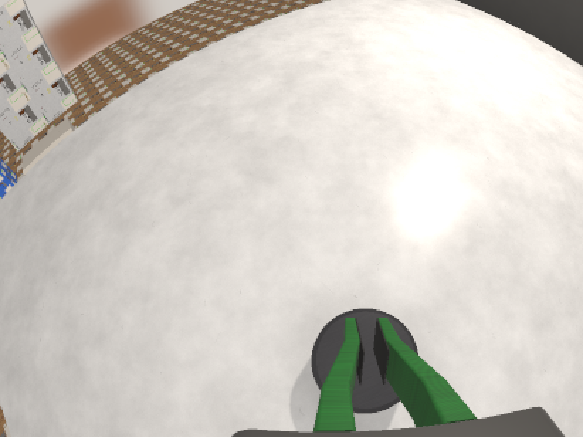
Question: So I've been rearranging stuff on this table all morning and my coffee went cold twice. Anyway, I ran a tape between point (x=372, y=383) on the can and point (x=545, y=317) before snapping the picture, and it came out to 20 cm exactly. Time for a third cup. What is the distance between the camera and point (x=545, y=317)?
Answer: 23.3 cm

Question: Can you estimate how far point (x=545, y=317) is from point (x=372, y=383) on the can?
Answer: 20 cm

